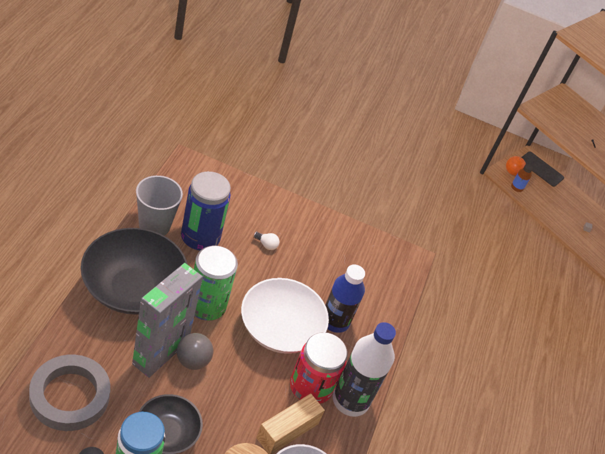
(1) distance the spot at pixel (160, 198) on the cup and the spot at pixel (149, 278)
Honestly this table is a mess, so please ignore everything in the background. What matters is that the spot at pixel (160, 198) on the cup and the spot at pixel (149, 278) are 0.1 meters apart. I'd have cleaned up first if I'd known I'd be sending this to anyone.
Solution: 0.1 meters.
